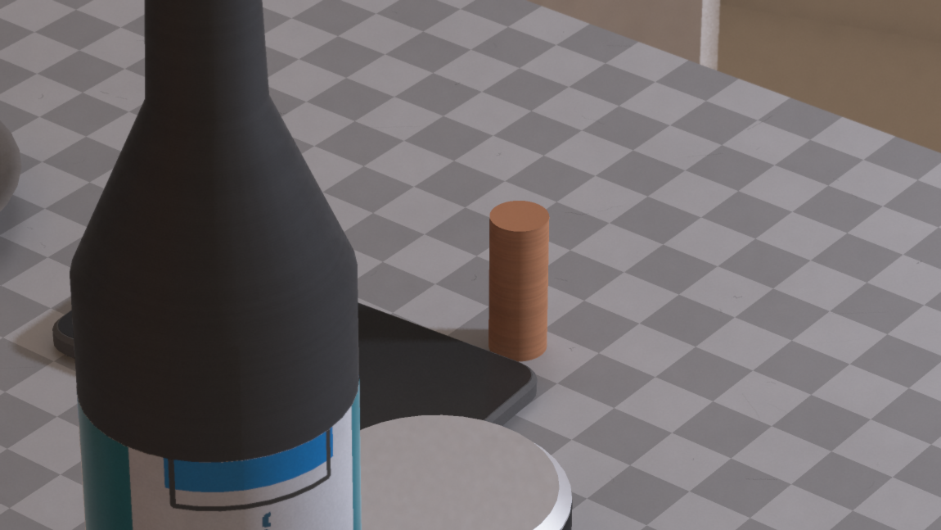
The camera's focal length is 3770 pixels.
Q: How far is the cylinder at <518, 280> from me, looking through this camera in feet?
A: 4.2
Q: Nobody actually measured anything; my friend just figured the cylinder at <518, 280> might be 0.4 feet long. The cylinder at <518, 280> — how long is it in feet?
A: 0.2
